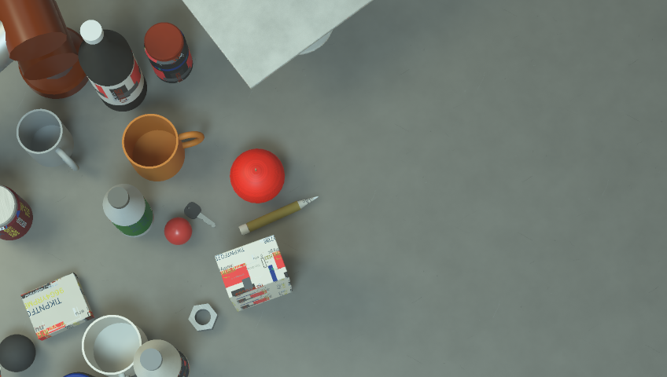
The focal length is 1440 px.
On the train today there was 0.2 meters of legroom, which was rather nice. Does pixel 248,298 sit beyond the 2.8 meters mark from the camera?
nope

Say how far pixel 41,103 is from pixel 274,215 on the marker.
0.4 meters

